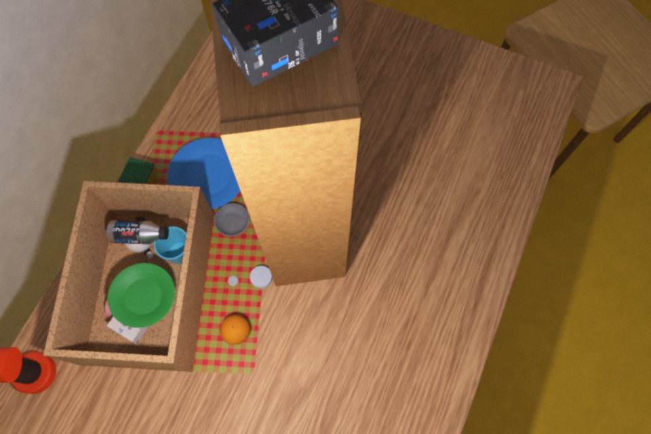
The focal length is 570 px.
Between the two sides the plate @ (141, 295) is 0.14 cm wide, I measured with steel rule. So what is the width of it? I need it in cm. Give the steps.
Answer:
0.14 cm can't be right, so I'll go by the picture.
Depth ≈ 123.0 cm
Edge pixels: (116, 319), (165, 271)
Size in the image = sqrt((165 - 116)^2 + (319 - 271)^2) = 69 px
Real size = depth * size in the image / focal length = 123.0 * 69 / 570 = 14.9 cm
